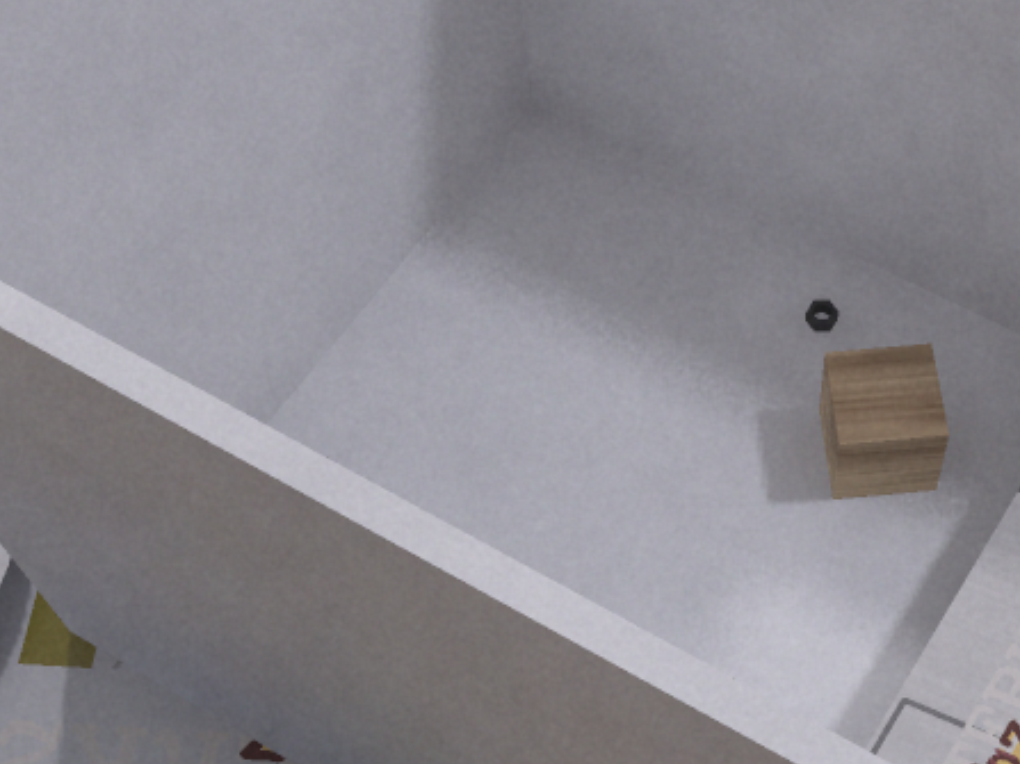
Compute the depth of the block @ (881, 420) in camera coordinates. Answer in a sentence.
Relative to the camera, the block @ (881, 420) sits at a depth of 53.1 centimetres.
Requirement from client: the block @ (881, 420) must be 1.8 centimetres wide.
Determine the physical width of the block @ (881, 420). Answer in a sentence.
For the block @ (881, 420), the width is 3.8 centimetres.
